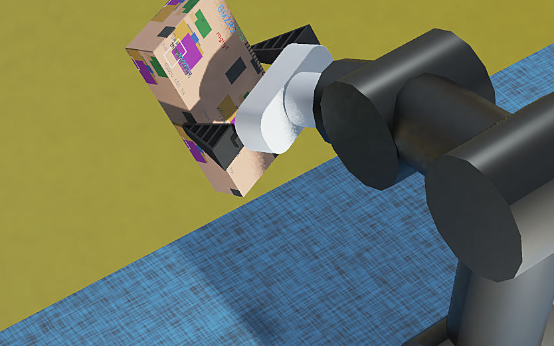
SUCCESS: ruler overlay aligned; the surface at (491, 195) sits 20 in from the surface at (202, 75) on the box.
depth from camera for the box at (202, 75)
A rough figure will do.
~66 in.
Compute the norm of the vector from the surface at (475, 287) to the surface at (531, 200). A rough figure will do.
~6 in.
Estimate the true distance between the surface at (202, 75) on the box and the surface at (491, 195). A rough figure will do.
20 in.
